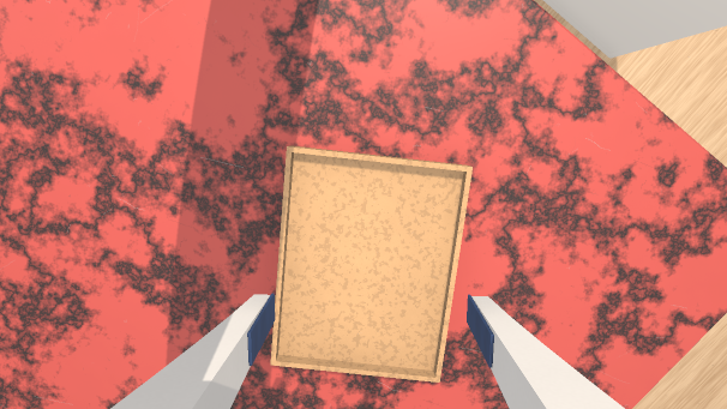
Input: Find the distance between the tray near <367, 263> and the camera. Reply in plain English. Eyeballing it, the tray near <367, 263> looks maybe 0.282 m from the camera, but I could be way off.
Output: The depth of the tray near <367, 263> is 0.332 m.
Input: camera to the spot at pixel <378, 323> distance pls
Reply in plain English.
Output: The spot at pixel <378, 323> sits 0.341 m from the camera.
